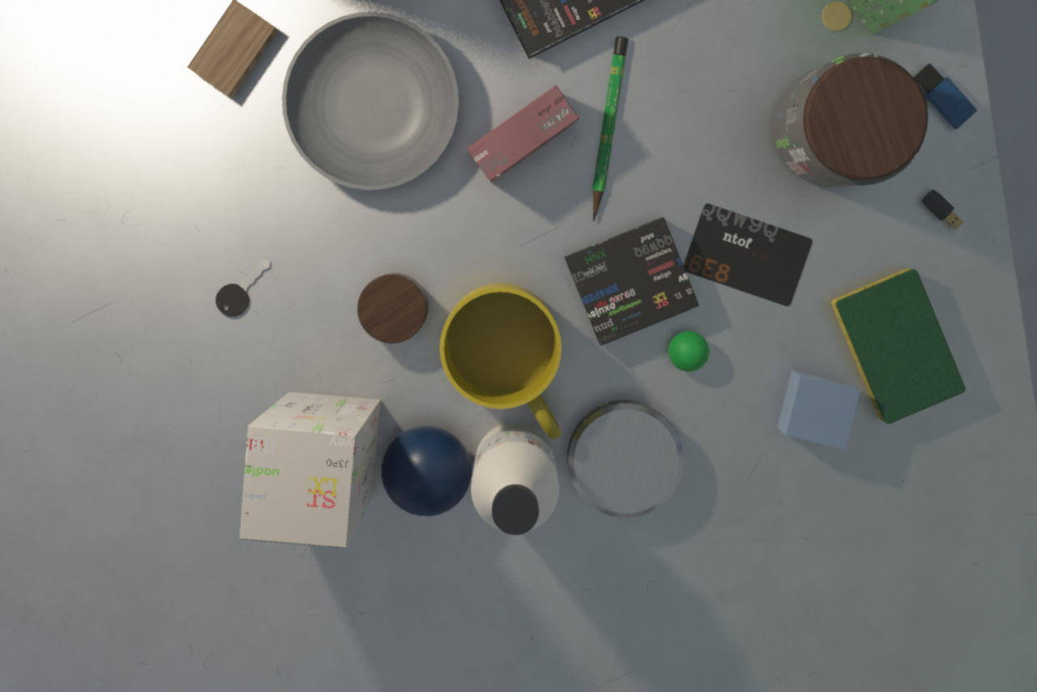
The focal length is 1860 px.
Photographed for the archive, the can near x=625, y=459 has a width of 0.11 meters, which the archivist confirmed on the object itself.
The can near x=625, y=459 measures 0.11 meters across.
